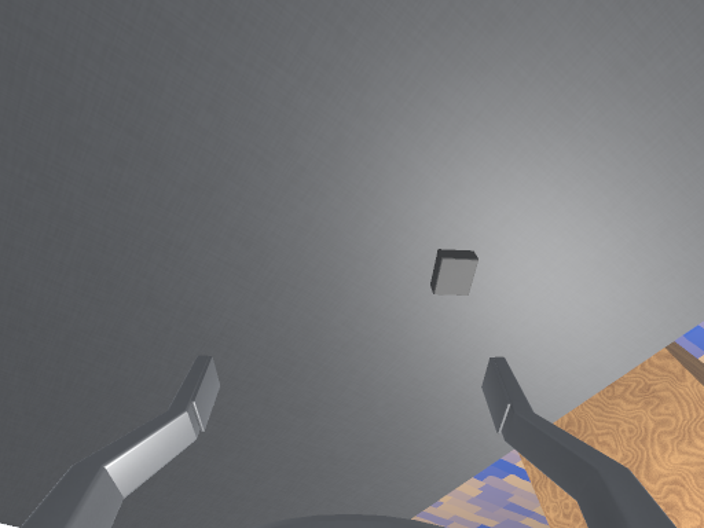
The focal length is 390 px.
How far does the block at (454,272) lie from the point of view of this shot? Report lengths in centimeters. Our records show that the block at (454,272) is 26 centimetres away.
26 centimetres
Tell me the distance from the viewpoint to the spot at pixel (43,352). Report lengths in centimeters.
30 centimetres
